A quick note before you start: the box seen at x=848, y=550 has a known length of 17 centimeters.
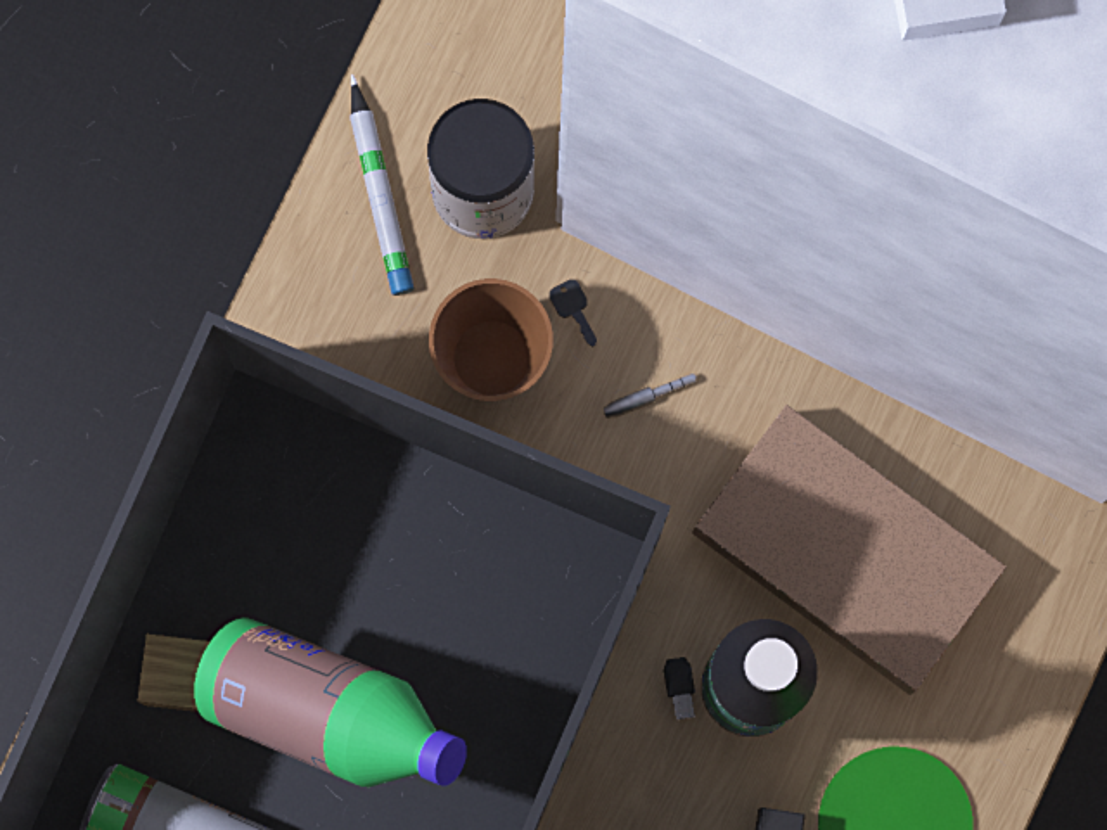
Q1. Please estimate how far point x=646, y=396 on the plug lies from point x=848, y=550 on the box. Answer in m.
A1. 0.16

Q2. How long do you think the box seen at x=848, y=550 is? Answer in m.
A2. 0.17

